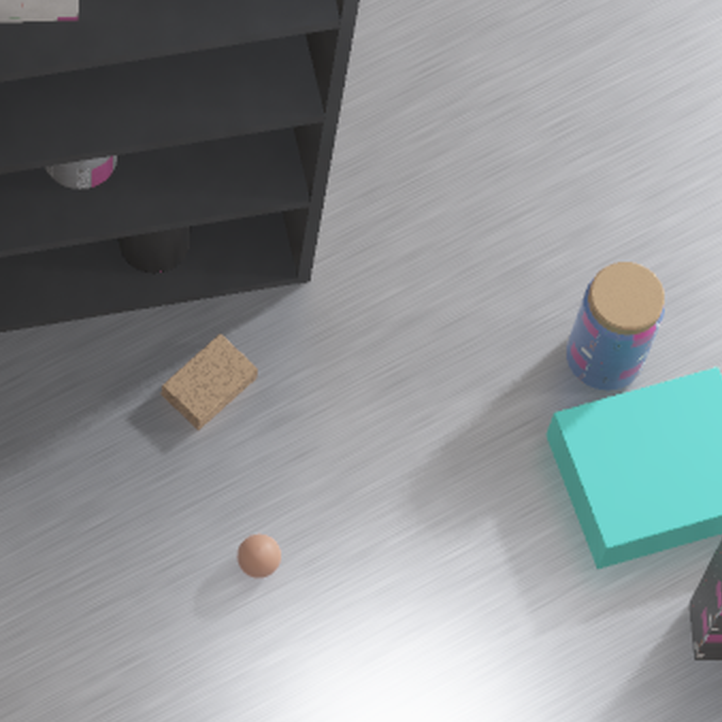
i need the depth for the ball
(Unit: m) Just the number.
3.18
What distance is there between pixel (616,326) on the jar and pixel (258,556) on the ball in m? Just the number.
0.38
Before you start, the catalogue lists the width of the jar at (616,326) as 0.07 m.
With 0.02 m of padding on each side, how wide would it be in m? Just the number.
0.11
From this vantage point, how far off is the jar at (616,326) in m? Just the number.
3.16
